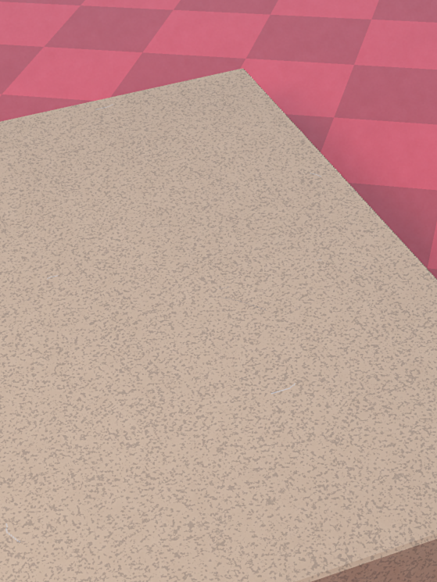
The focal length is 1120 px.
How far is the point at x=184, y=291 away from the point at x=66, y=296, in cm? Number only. 3.6
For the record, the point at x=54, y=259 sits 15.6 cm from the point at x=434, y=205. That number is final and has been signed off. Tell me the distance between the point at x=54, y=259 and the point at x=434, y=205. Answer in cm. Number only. 15.6
